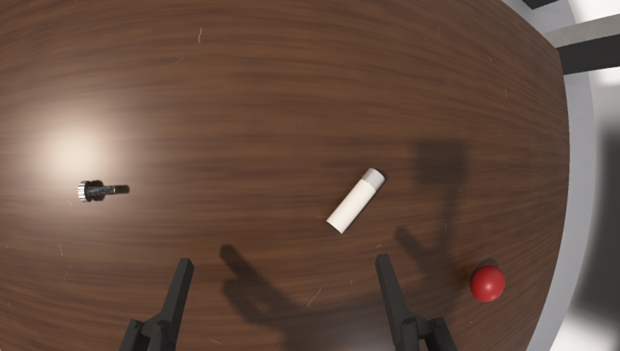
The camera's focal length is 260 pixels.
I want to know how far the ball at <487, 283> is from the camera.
208 mm or so.

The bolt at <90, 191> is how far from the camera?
The depth is 124 mm.

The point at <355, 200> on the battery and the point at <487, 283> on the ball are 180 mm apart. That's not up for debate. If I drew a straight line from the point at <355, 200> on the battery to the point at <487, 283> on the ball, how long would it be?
I get 180 mm.

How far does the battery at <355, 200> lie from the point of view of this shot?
168 mm.

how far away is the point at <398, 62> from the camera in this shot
It's 187 mm away.

